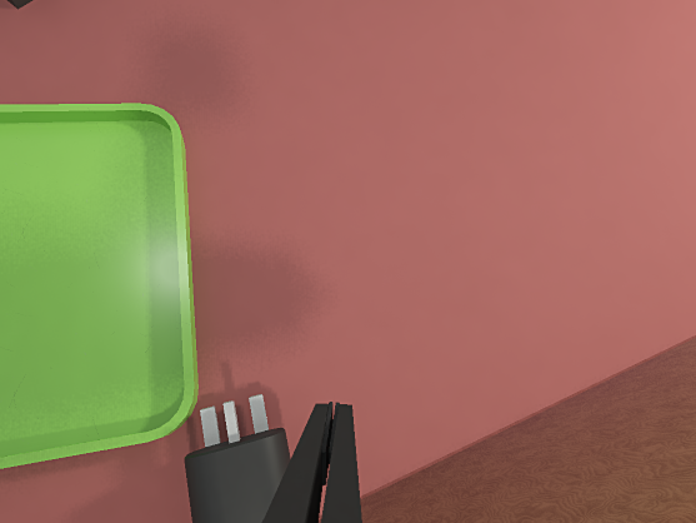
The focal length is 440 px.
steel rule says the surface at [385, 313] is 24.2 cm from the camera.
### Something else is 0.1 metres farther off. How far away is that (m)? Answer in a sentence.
Going by the figure you gave, it's 0.342 metres.

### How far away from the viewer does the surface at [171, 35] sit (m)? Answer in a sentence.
That's 0.272 metres.

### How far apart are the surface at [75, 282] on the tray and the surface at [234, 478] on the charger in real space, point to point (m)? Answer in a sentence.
It comes to 0.124 metres.

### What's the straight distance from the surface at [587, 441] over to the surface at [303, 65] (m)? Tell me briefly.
0.37 metres

